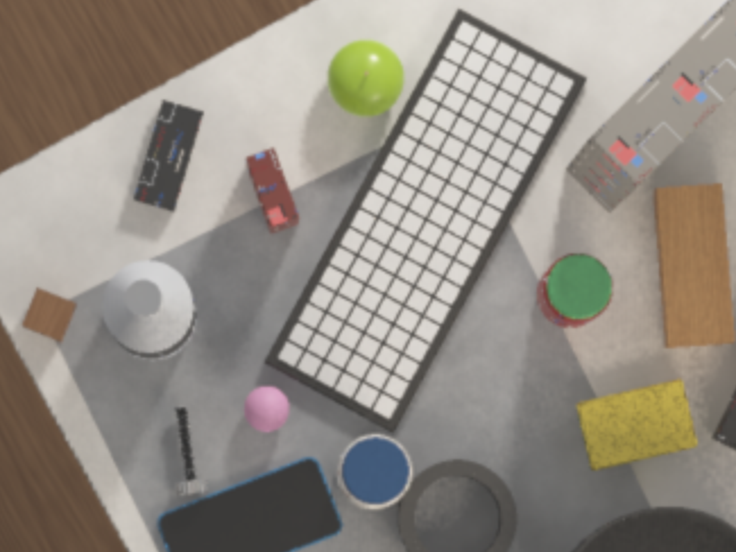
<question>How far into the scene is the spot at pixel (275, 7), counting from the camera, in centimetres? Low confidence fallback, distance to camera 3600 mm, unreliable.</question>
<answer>459 centimeters</answer>
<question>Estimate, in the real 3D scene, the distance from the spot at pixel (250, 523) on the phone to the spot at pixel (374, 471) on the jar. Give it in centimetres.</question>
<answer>17 centimeters</answer>
